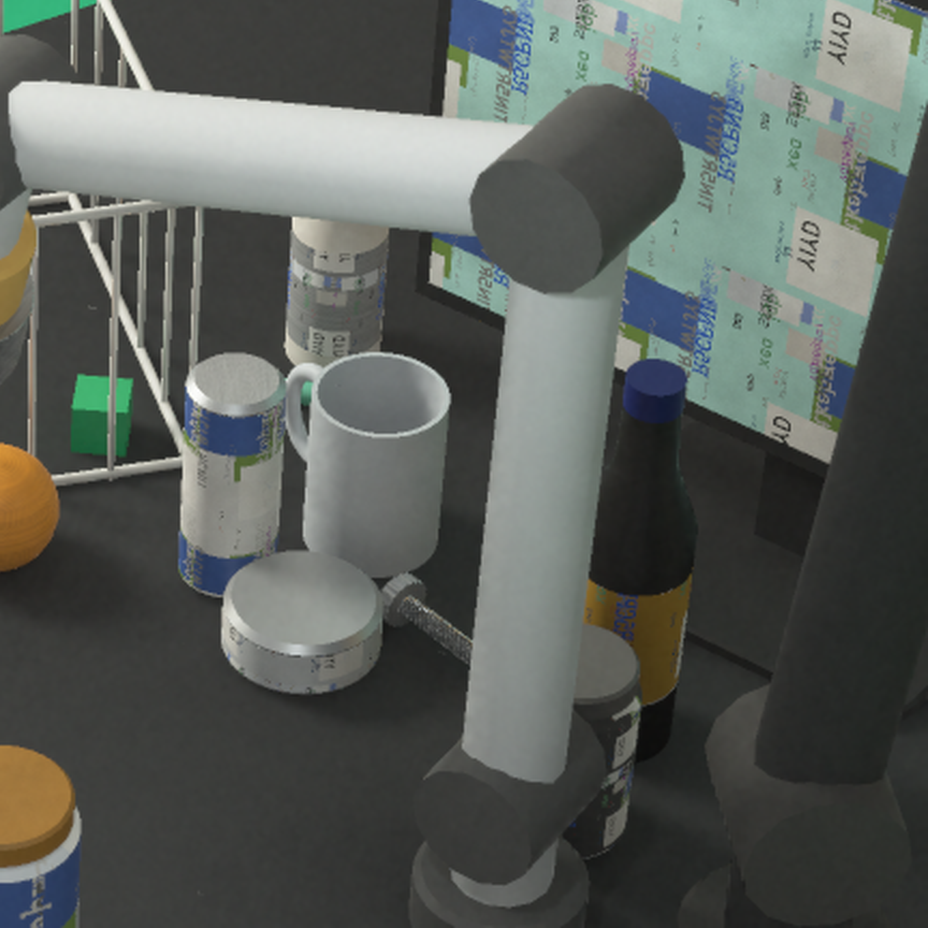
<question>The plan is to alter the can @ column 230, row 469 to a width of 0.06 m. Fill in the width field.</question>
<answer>Approx. 0.05 m.</answer>
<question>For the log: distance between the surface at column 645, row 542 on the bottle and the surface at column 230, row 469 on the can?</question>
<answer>Approx. 0.24 m.</answer>
